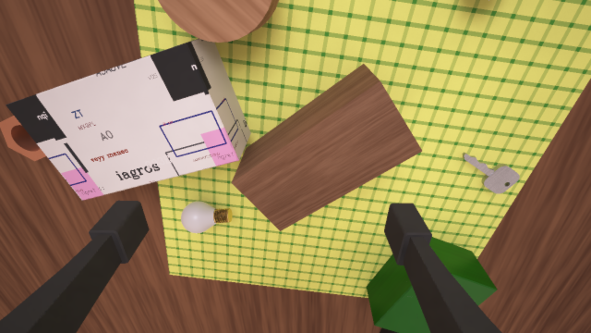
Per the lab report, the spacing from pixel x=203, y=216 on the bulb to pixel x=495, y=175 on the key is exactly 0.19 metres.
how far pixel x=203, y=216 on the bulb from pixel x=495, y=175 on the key According to the information above, 0.19 metres.
